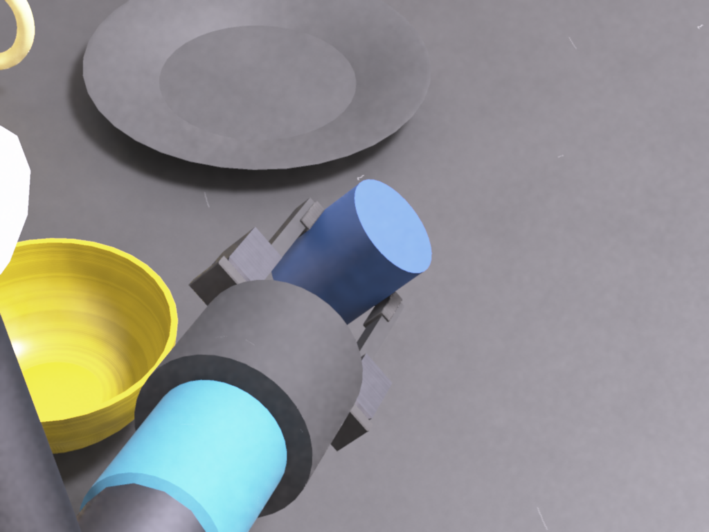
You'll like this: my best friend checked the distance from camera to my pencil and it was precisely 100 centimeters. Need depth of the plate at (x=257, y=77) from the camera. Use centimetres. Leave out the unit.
101.4
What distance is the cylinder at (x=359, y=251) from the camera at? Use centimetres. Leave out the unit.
69.8
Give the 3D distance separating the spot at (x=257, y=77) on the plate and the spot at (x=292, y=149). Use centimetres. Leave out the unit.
8.6
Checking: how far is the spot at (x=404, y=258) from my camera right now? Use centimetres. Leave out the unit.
70.6
